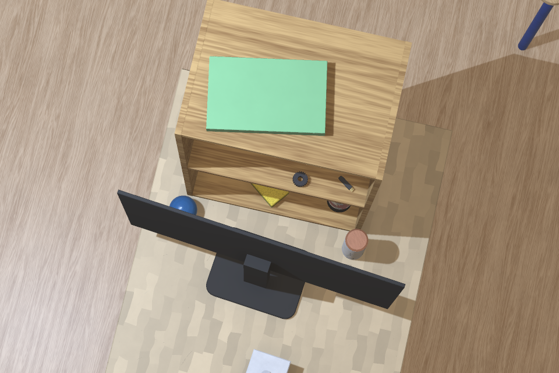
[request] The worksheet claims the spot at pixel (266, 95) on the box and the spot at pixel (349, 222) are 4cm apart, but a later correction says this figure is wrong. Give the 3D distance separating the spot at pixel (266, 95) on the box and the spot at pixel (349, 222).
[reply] 70cm.
